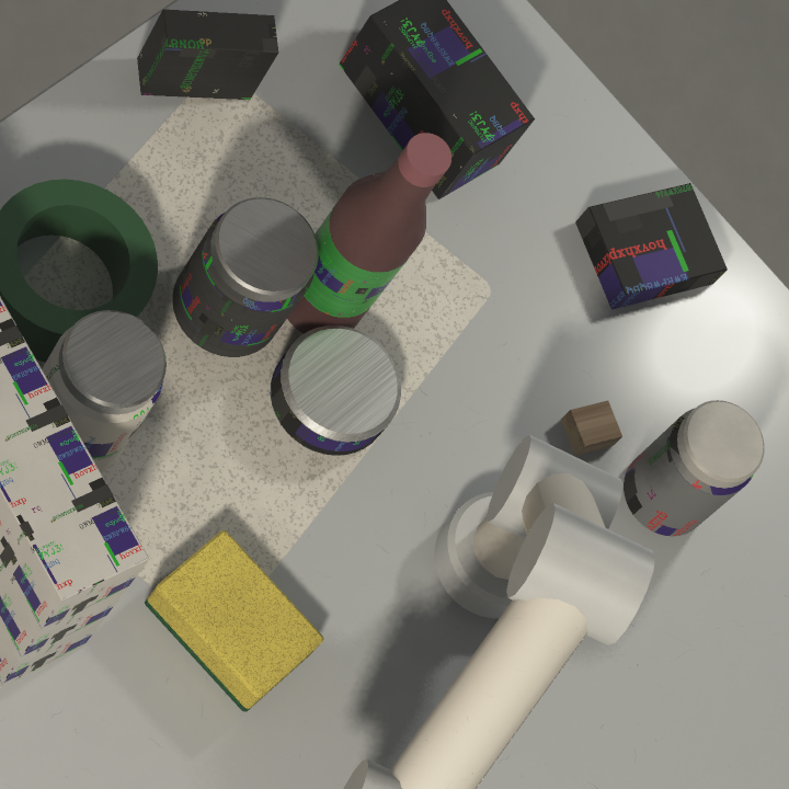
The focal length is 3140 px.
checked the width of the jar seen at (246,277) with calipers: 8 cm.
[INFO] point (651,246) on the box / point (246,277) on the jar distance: 37 cm
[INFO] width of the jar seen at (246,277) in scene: 8 cm
